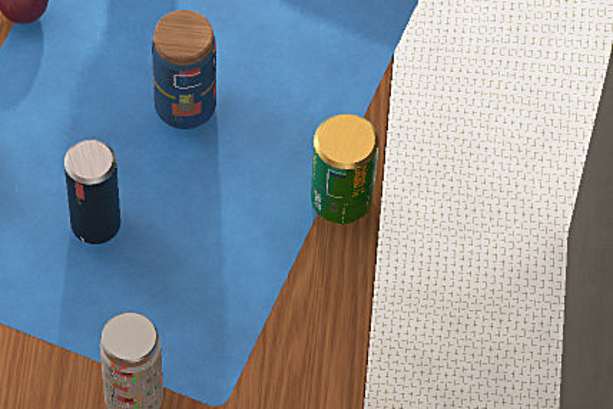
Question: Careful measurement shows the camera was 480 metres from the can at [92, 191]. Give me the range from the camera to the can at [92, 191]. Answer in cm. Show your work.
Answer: 480 metres can't be right, so I'll go by the picture.
Physical span ≈ 5.1 cm
Opposite edges: (68, 193), (118, 189)
Span in pixels = √((118 - 68)² + (193 - 189)²) = 50 px
Focal length ≈ 2640 px
Depth = focal length · physical span / span in pixels = 2640 · 5.1 / 50 = 269.3 cm
